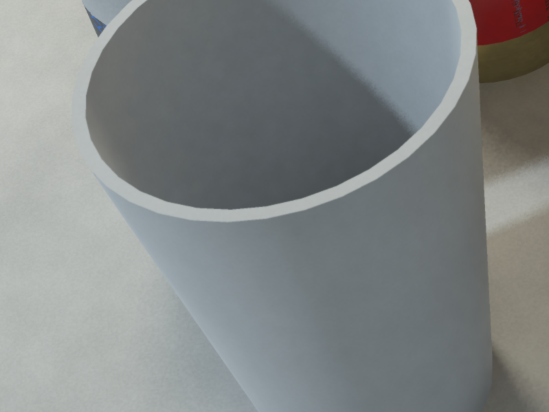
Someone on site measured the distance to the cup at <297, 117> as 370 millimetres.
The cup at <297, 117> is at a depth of 370 millimetres.
